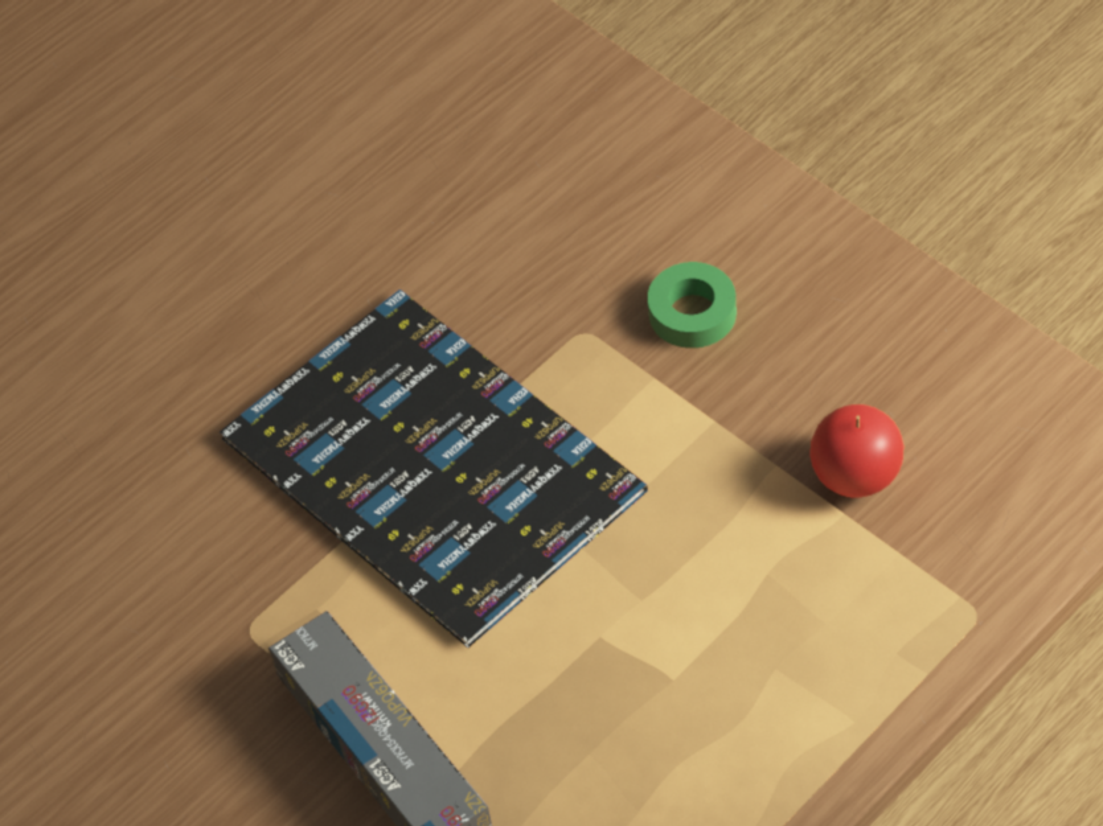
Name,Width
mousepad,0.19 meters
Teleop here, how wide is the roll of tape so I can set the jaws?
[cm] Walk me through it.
Distance ≈ 184.1 cm
Edges: (648, 305), (735, 305)
Span in the image = 735 − 648 = 87 px
Focal length ≈ 2680 px
True span = distance × span in the image / focal length = 184.1 × 87 / 2680 = 6.0 cm
